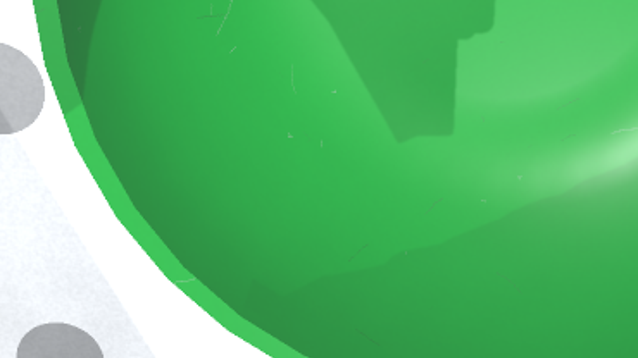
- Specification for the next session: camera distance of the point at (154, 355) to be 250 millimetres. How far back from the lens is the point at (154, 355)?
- 180 millimetres.
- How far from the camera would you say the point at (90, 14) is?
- 125 millimetres.
